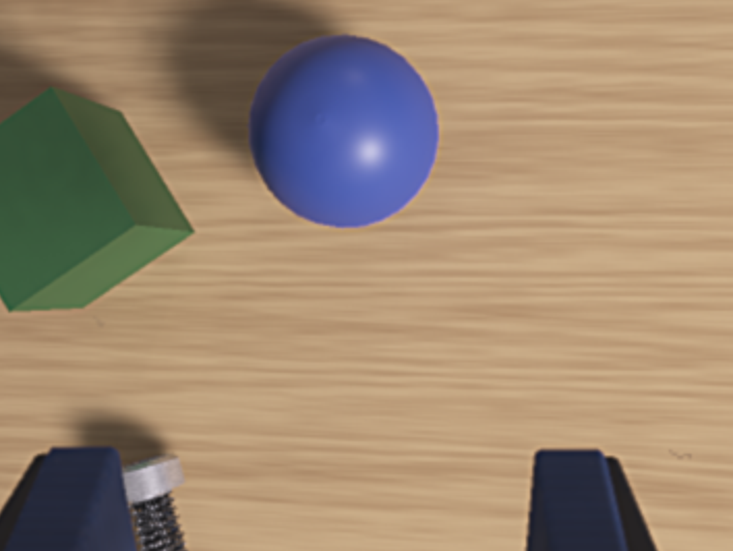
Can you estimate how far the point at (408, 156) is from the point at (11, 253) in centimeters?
9.2

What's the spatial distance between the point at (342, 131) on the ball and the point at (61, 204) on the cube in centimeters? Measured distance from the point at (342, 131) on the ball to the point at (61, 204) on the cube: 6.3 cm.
6.3

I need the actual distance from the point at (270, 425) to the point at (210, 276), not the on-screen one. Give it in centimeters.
3.8

